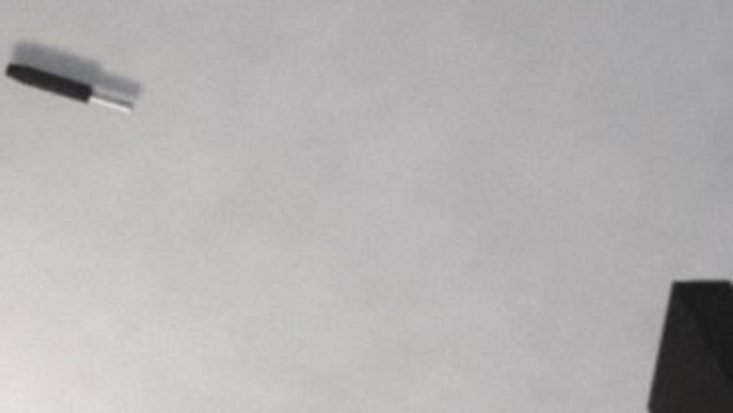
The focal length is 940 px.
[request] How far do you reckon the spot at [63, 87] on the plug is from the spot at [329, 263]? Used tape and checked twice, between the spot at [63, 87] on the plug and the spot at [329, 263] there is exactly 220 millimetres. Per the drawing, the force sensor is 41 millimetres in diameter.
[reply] 220 millimetres
